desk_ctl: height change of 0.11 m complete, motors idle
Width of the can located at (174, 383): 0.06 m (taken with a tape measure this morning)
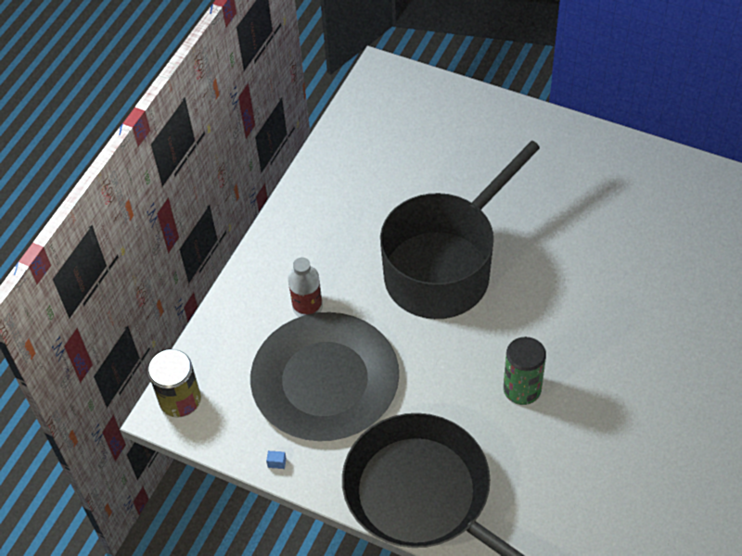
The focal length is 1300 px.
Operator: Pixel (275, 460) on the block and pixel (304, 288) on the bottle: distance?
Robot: I get 0.26 m.
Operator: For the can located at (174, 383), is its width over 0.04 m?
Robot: yes
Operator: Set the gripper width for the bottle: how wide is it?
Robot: 0.04 m
